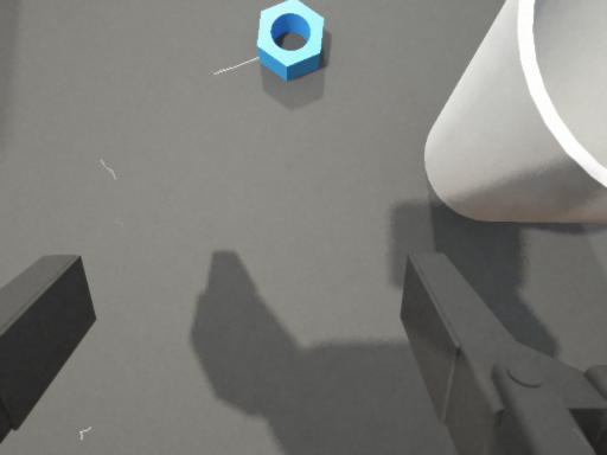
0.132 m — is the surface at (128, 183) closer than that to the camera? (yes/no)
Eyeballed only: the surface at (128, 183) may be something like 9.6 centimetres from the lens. no
